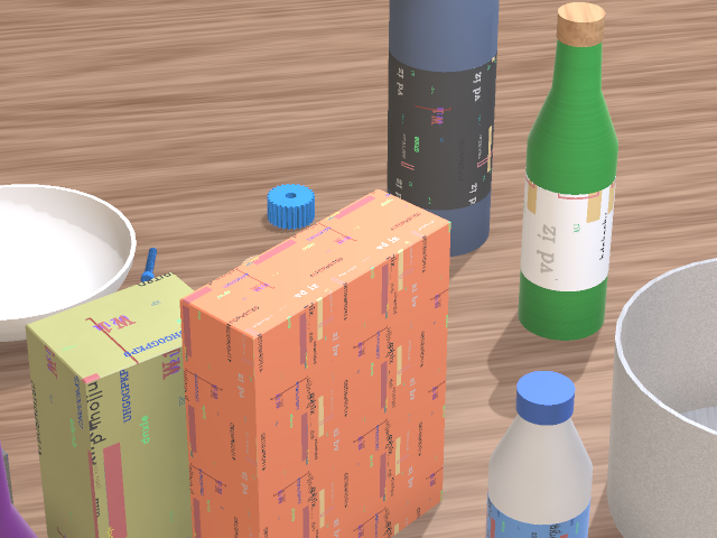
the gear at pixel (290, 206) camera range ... 147.4 centimeters.
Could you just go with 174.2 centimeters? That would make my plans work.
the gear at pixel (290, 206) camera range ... 147.4 centimeters.
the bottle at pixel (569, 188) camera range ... 129.8 centimeters.
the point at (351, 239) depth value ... 109.3 centimeters.
